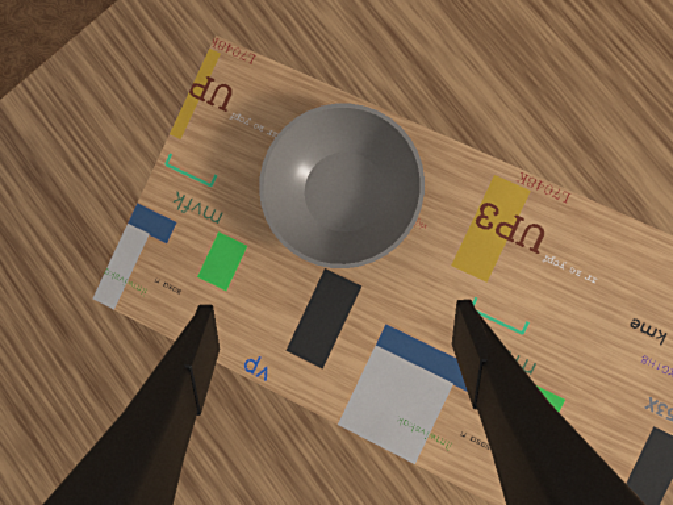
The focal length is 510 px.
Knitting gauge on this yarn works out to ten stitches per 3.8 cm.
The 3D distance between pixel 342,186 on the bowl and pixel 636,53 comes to 22.6 cm.
